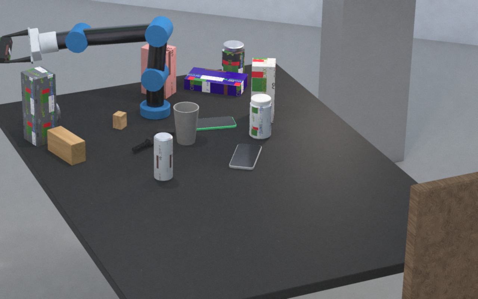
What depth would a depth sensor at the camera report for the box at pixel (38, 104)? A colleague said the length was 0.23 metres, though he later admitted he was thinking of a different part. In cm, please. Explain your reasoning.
Physical size ≈ 23.4 cm
Edges: (37, 67), (41, 145)
Apparent size = sqrt((41 - 37)^2 + (145 - 67)^2) = 78 px
Focal length ≈ 1470 px
Depth = focal length * physical size / apparent size = 1470 * 23.4 / 78 = 441.0 cm
